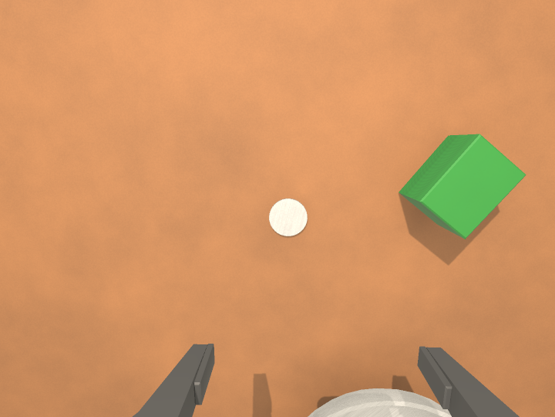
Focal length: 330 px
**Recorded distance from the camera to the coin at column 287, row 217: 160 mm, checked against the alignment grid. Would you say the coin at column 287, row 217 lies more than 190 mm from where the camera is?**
no

